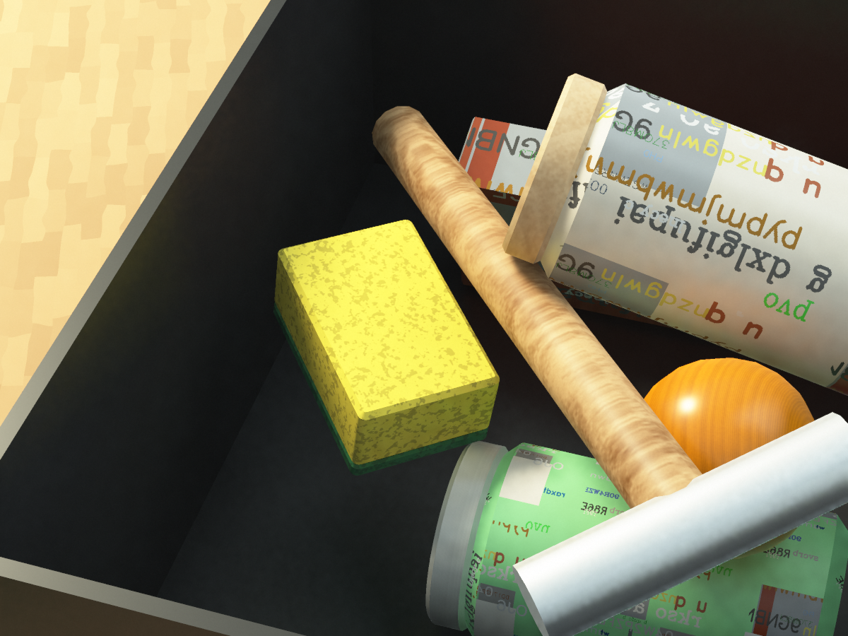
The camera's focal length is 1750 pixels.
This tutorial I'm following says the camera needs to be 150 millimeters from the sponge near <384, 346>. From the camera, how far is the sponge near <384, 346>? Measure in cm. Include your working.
True span ≈ 6.6 cm
Opposite edges: (306, 380), (459, 307)
Apparent span = √((459 − 306)² + (380 − 307)²) = 170 px
Depth = focal length × true span ÷ apparent span = 1750 × 6.6 ÷ 170 = 67.9 cm
